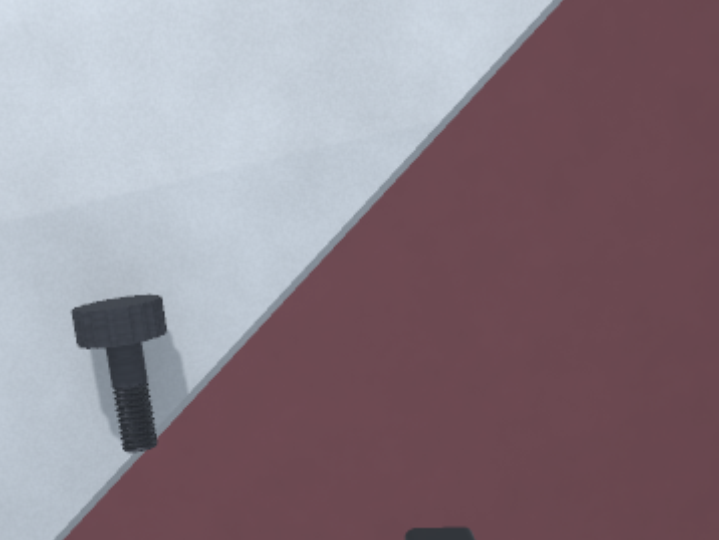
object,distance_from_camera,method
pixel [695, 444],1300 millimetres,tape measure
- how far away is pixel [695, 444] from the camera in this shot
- 1300 millimetres.
